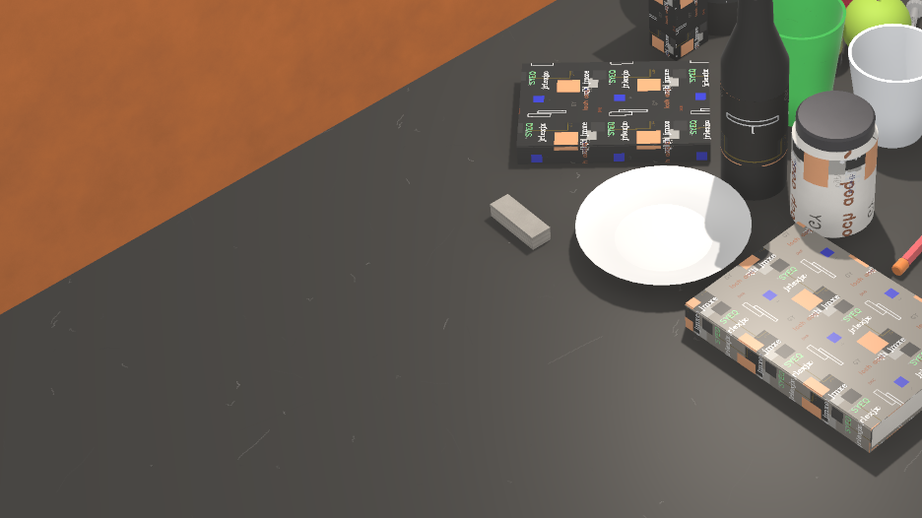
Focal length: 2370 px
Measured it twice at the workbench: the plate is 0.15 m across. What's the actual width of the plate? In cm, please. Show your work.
True span = 15.0 cm (as stated)
Answer: 15.0 cm
